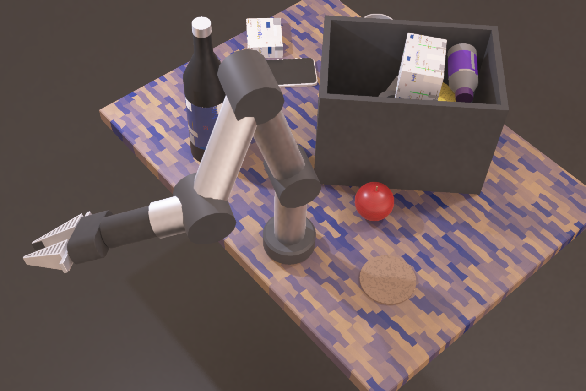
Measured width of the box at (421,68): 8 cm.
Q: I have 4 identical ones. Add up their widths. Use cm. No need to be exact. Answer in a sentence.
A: That would be 32 cm.
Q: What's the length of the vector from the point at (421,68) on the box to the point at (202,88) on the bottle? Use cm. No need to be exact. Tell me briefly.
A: Straight line: 41 cm.
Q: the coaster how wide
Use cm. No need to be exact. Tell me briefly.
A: 11 cm
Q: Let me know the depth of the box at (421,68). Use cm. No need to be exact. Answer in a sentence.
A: It's 151 cm away.
